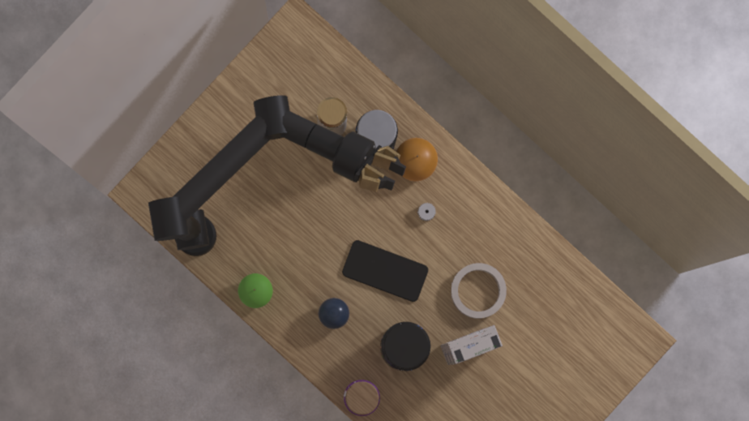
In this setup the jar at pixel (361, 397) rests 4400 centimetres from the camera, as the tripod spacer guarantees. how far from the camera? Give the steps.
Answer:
4400 centimetres can't be right, so I'll go by the picture.
True size: about 6.2 cm
Edge pixels: (344, 397), (379, 397)
Size in pixels = 379 - 344 = 35 px
Focal length: about 1570 px
Distance from the camera = focal length * true size / size in pixels = 1570 * 6.2 / 35 = 278.1 cm
